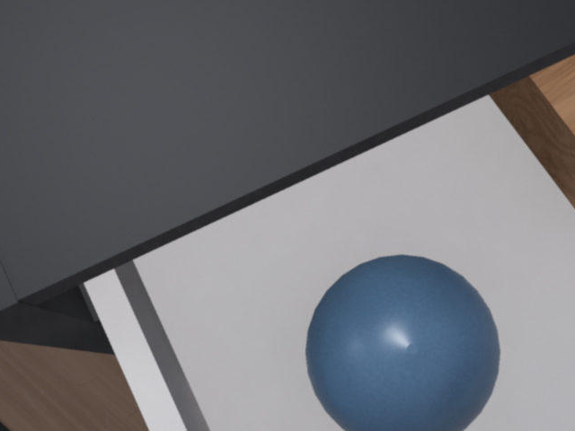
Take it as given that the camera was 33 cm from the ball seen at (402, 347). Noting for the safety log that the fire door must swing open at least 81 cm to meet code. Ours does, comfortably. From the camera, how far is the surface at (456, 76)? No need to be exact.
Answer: Depth: 30 cm.
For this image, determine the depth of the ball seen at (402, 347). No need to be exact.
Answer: 33 cm, as you mentioned.
